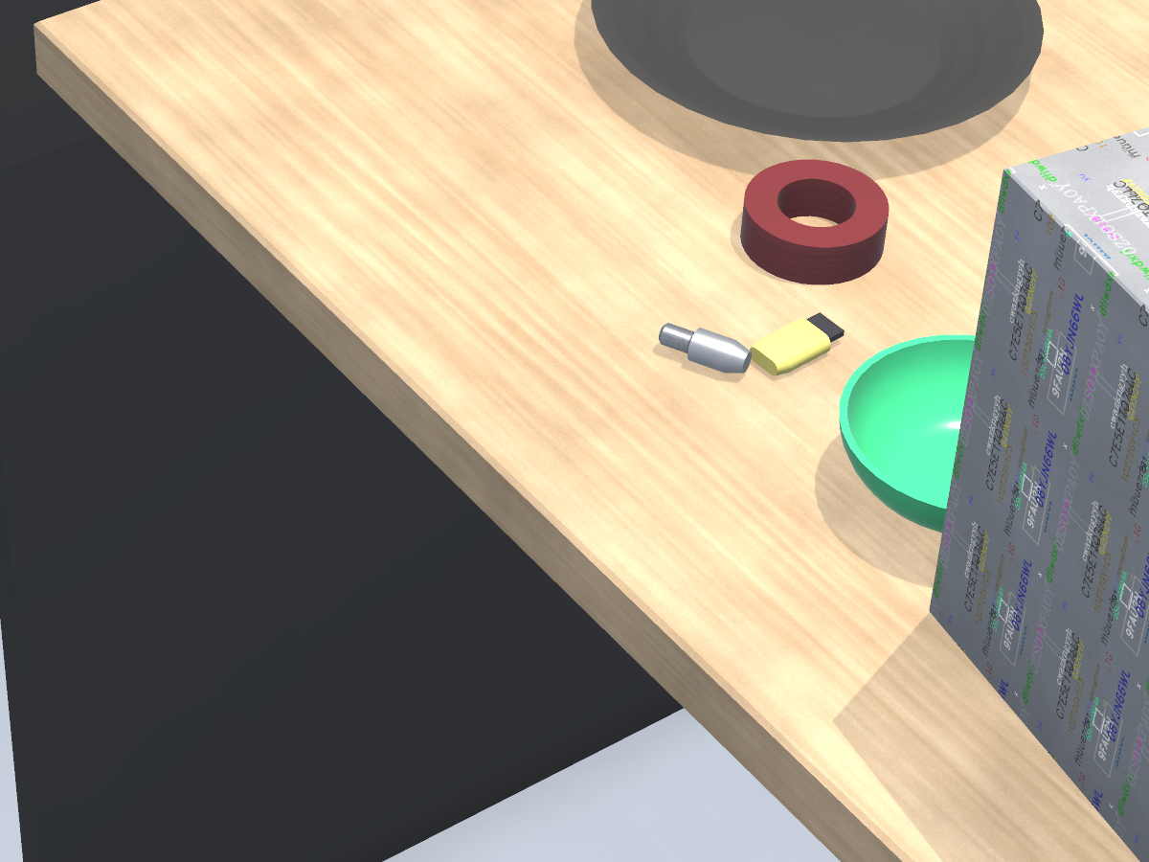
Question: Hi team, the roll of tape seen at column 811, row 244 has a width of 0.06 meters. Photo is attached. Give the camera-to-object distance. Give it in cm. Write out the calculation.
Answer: Physical size ≈ 6.0 cm (given)
Edges: (742, 214), (886, 229)
Size in pixels = √((886 - 742)² + (229 - 214)²) = 145 px
Focal length ≈ 3250 px
Depth = focal length × physical size / size in pixels = 3250 × 6.0 / 145 = 134.5 cm
